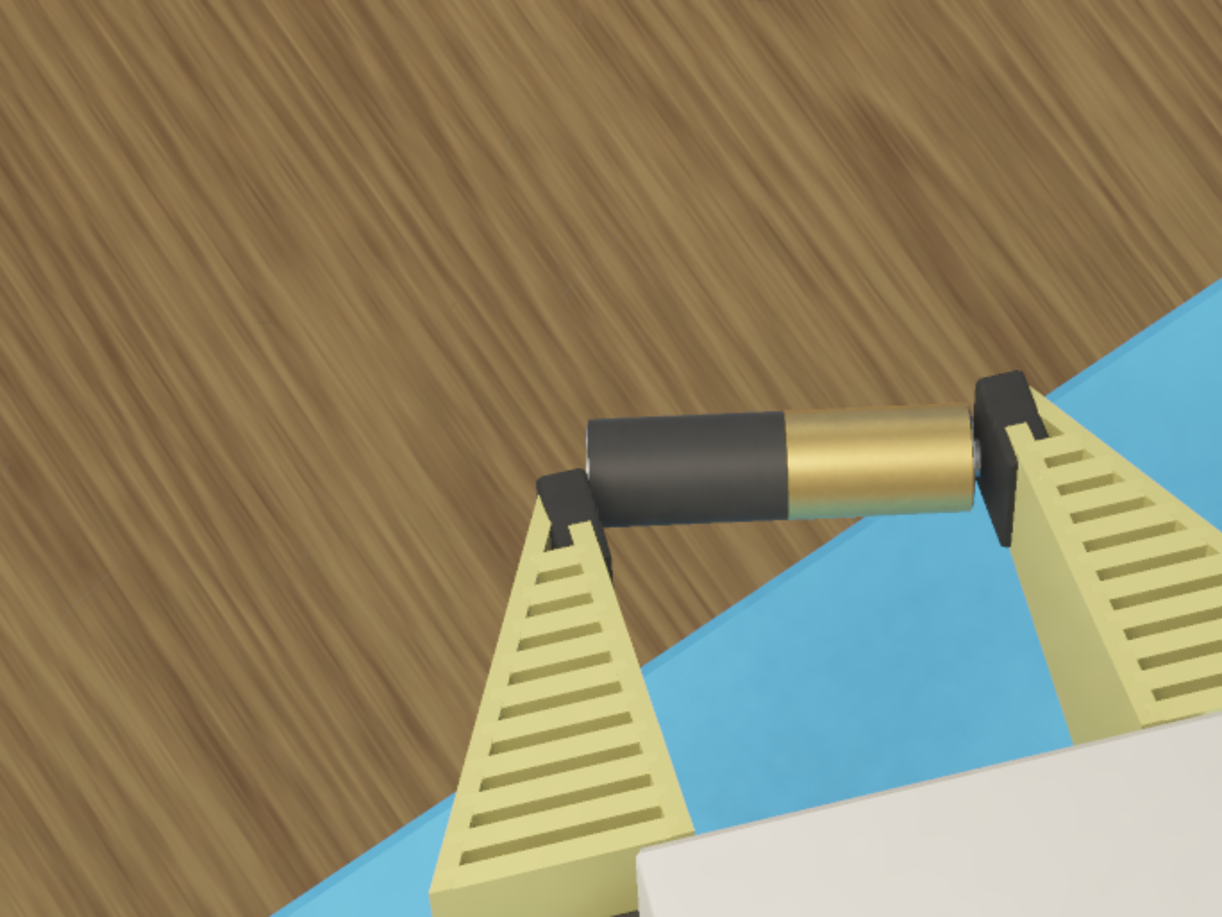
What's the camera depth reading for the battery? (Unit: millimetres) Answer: about 488 millimeters
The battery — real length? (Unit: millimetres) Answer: about 51 millimeters
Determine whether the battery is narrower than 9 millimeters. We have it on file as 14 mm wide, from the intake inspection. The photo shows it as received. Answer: no
